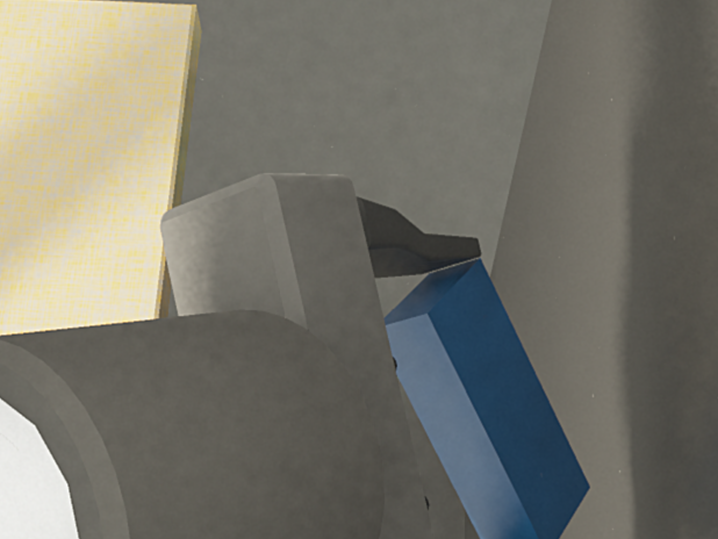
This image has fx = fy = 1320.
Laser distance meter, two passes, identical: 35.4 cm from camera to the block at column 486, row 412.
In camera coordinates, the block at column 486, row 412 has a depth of 35.4 cm.
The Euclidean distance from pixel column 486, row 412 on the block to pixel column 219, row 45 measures 117.6 cm.
